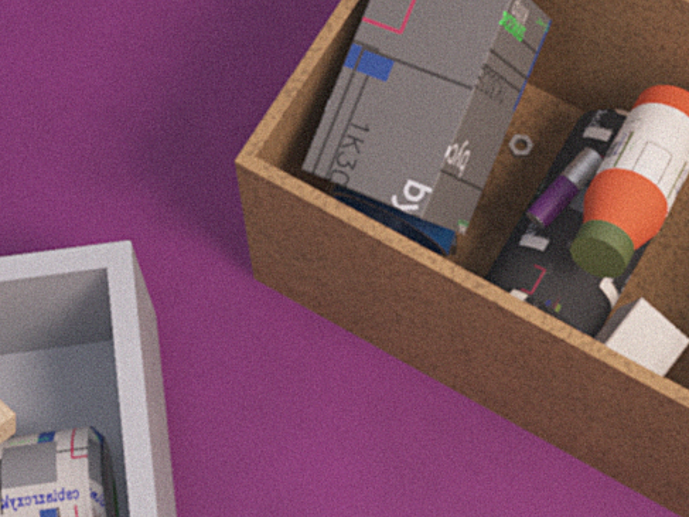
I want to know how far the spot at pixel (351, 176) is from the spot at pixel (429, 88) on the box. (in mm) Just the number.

58

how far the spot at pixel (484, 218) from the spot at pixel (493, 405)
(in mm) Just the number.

117

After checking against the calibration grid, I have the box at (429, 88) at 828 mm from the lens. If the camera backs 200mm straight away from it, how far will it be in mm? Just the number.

1028

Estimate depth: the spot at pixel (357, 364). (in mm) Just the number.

968

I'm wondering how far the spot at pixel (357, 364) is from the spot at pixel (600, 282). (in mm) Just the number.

150

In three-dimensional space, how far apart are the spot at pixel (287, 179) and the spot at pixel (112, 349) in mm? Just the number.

202

